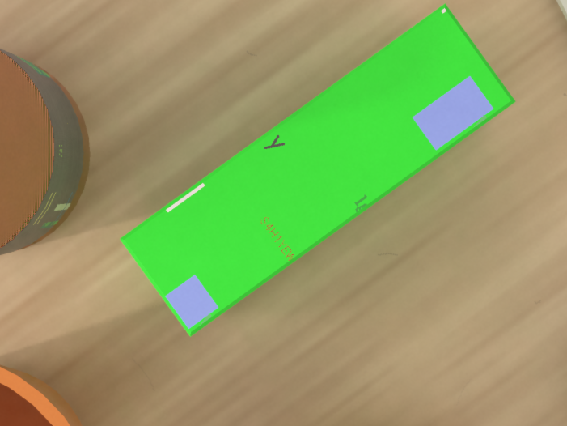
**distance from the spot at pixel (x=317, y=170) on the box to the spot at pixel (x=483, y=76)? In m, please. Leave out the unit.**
0.041

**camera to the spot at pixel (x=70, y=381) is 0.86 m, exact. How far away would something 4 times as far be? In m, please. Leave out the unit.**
3.44

